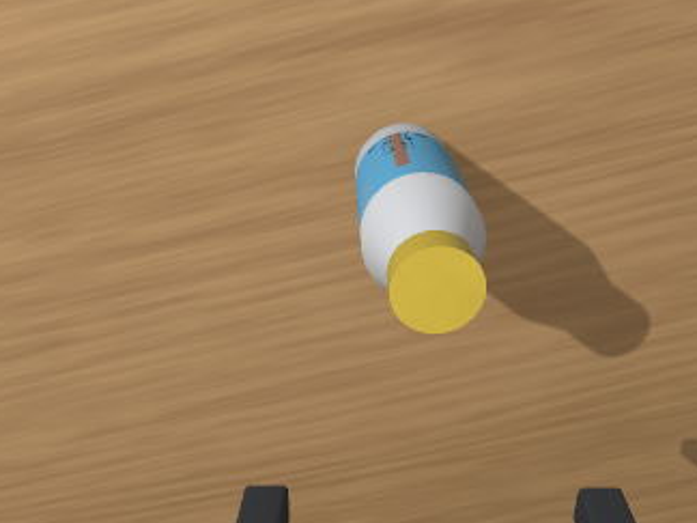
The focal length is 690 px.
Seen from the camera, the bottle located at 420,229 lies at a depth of 8.7 inches.
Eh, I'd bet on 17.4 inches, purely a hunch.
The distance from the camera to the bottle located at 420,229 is 8.7 inches.
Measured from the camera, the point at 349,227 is 13.2 inches away.
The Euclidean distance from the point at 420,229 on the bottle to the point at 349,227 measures 4.5 inches.
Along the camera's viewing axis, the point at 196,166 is 12.6 inches out.
